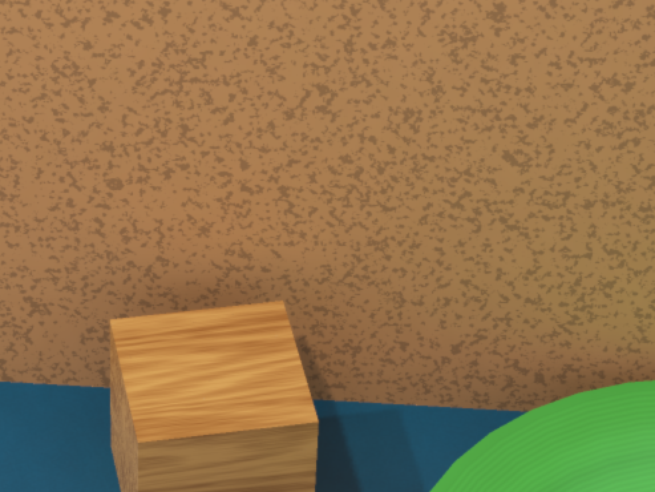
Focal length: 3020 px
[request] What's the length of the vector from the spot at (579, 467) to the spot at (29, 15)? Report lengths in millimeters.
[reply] 180 millimetres
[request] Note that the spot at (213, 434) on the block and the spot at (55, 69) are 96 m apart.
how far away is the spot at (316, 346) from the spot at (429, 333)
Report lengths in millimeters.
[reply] 30 millimetres
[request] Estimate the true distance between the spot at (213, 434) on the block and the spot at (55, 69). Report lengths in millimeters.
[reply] Roughly 96 millimetres. The 96 m figure must have the wrong number or unit.
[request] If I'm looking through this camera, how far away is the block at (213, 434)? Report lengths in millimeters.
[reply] 723 millimetres
